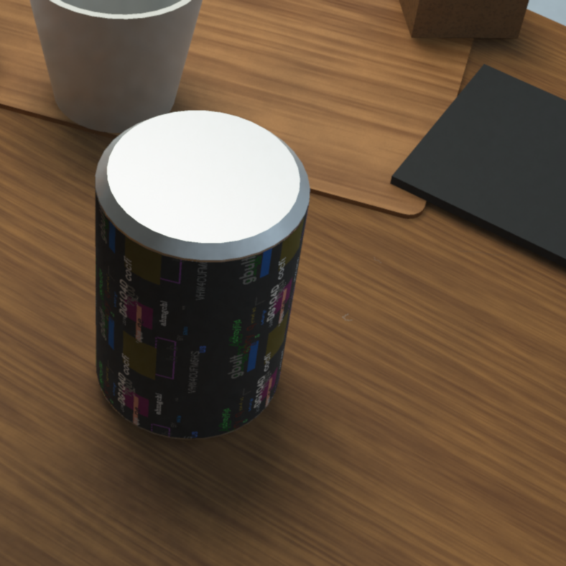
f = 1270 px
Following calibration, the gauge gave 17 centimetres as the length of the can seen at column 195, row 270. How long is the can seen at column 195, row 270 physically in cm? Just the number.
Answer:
17
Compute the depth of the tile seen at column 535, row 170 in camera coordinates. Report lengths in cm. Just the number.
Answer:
83.4
